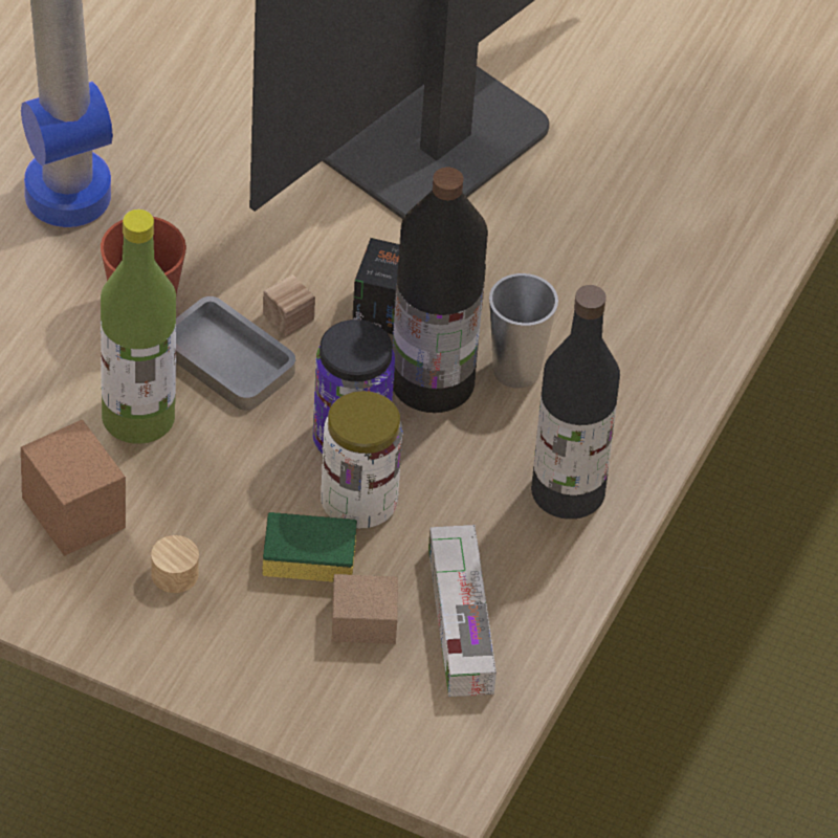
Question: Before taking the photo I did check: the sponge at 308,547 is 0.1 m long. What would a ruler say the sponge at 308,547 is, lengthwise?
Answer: You said it's 0.1 m.

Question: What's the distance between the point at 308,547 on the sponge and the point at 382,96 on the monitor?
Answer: 0.59 m

